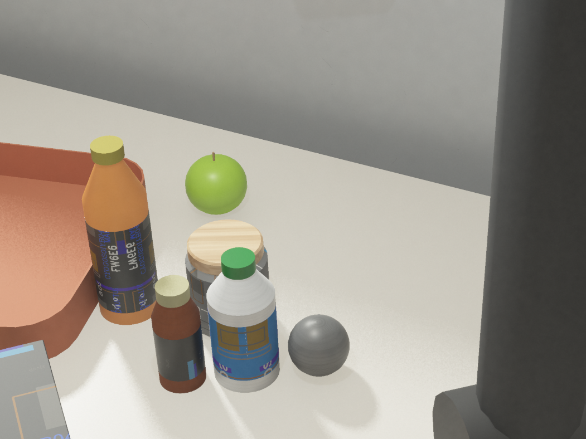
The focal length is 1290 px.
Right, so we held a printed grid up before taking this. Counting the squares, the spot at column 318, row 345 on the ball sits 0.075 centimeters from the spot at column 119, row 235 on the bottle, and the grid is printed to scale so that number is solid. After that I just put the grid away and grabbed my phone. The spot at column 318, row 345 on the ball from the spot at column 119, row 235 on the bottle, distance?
0.075 centimeters can't be right. It looks like about 21.2 centimeters.

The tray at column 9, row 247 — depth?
That's 136.6 centimeters.

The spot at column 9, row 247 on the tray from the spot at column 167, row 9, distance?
Estimated: 38.1 centimeters.

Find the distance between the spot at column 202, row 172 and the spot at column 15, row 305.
It comes to 23.8 centimeters.

